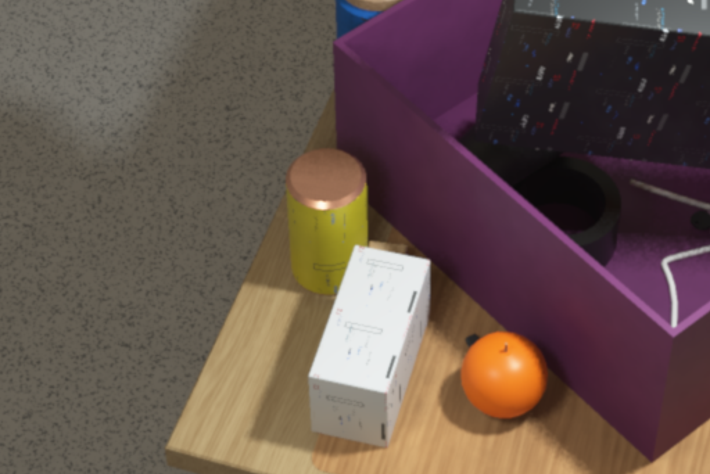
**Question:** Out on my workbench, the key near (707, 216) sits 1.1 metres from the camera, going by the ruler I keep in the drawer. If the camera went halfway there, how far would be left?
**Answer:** 0.55 metres.

